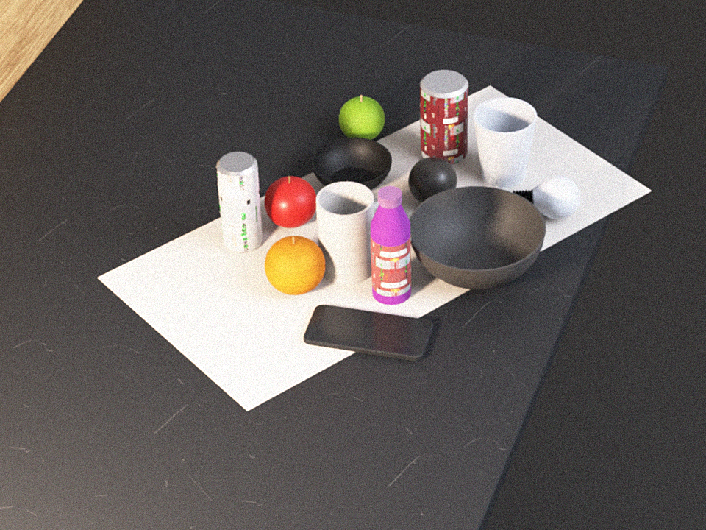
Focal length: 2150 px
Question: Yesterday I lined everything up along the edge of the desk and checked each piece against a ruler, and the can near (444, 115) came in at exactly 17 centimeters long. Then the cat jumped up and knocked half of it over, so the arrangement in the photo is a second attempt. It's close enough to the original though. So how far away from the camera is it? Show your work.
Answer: True size = 17.0 cm (from the question)
Edges: (444, 70), (444, 159)
Size in pixels = 159 − 70 = 89 px
Distance from the camera = focal length × true size / size in pixels = 2150 × 17.0 / 89 = 410.7 cm
